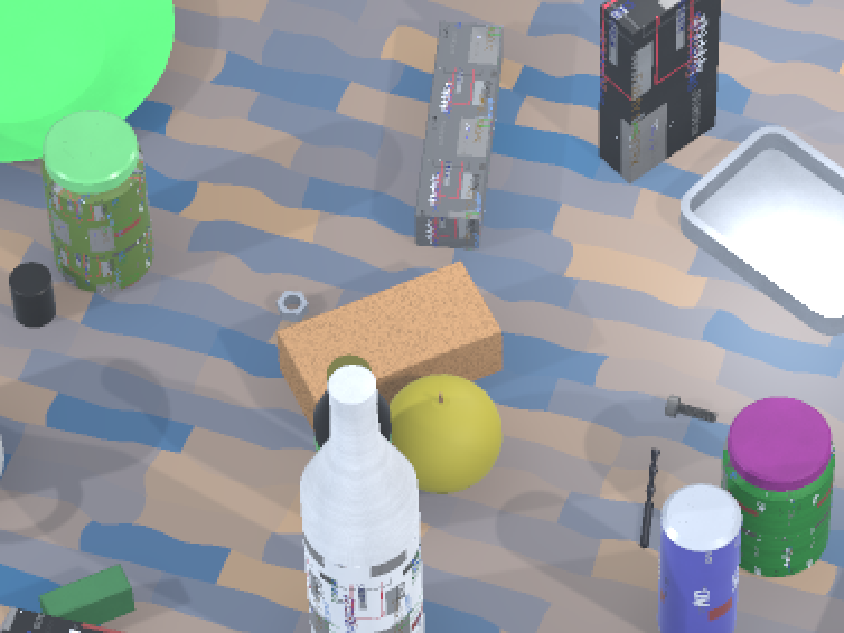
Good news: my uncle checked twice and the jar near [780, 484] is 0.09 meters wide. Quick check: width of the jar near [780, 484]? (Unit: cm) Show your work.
Real size = 9.0 cm (from the question)
No estimate is needed, so the answer is 9.0 cm.
